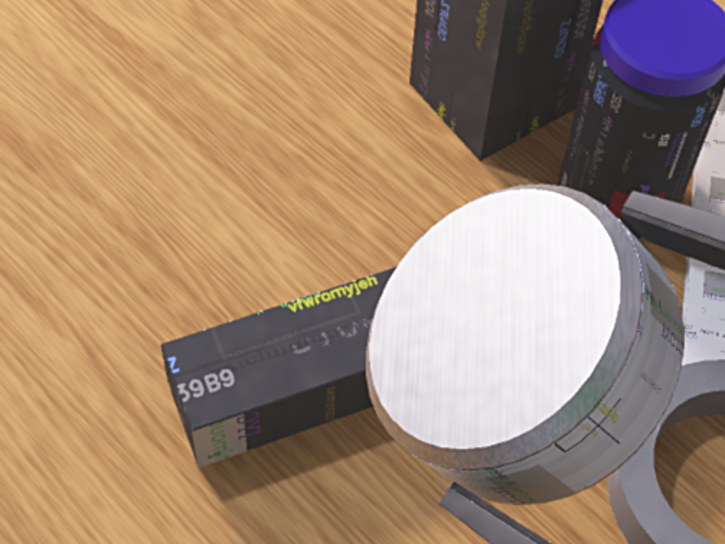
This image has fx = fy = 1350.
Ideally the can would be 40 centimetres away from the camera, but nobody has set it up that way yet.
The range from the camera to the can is 35 centimetres.
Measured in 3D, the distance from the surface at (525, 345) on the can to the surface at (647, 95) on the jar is 27.2 centimetres.
